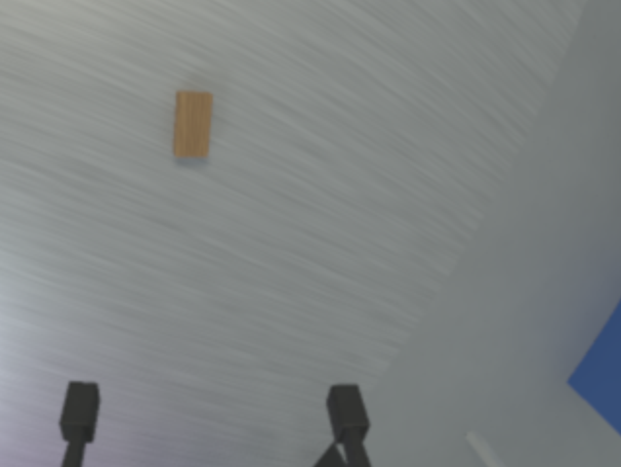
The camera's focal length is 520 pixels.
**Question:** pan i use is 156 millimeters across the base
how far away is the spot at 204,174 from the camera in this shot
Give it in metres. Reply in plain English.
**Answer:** Roughly 0.378 m from the viewpoint.

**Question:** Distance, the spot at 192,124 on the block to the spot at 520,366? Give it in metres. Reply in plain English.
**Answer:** It comes to 1.763 m.

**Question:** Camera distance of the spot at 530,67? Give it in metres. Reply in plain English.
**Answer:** Approximately 0.459 m.

